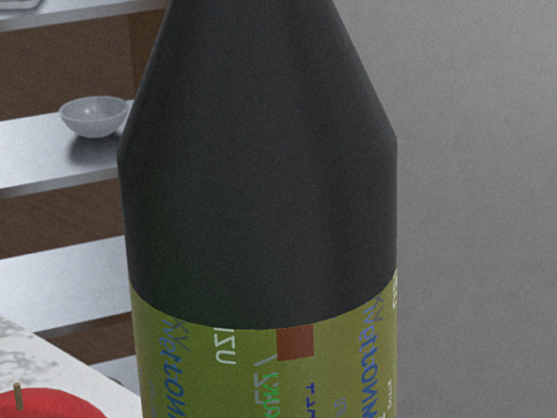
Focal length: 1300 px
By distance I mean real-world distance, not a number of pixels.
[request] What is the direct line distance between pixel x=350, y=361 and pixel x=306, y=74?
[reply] 79 mm
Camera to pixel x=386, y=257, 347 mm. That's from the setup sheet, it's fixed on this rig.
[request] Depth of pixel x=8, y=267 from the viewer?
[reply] 1612 mm
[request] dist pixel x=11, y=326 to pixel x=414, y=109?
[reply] 250 mm
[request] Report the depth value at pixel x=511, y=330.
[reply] 725 mm
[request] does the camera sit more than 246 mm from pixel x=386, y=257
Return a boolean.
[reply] true
